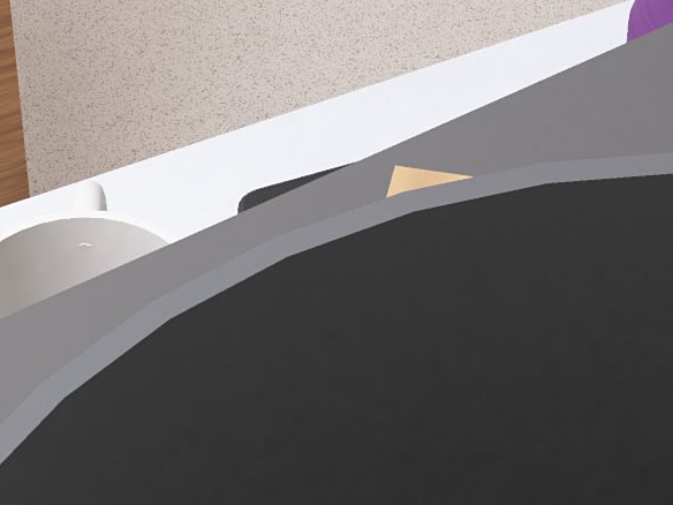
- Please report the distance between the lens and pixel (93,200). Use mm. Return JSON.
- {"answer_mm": 1025}
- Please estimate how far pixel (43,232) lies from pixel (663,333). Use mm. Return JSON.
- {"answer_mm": 659}
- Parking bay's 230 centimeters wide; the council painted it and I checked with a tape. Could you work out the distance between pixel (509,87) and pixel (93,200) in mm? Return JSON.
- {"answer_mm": 197}
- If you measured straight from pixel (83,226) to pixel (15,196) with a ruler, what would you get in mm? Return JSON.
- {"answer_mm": 917}
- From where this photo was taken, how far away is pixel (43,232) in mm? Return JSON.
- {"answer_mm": 1007}
